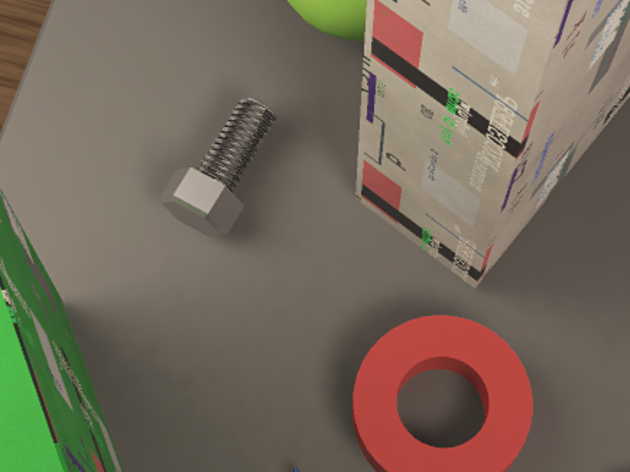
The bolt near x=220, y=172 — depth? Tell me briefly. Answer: The camera is separated from the bolt near x=220, y=172 by 59 cm.
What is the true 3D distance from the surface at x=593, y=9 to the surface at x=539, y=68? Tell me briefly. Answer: Measured in 3D, the distance from the surface at x=593, y=9 to the surface at x=539, y=68 is 2 cm.
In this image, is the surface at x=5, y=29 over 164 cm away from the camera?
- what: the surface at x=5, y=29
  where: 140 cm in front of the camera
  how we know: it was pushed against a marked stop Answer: no
